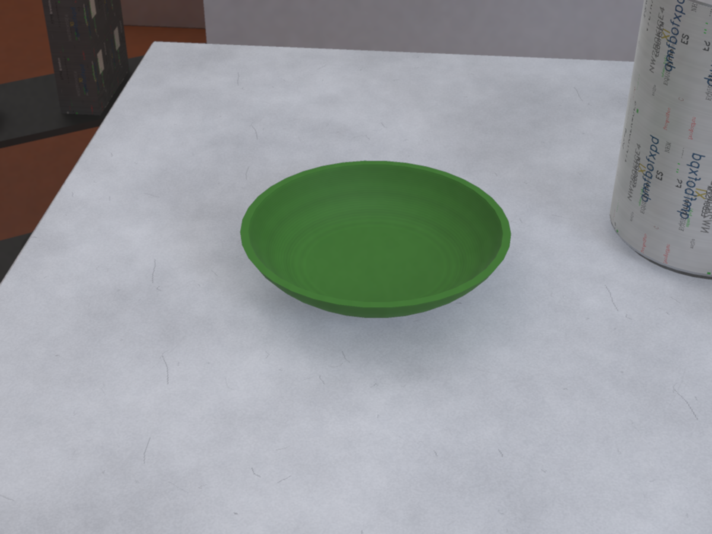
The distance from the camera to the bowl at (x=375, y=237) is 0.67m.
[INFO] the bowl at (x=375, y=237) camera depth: 0.67m.
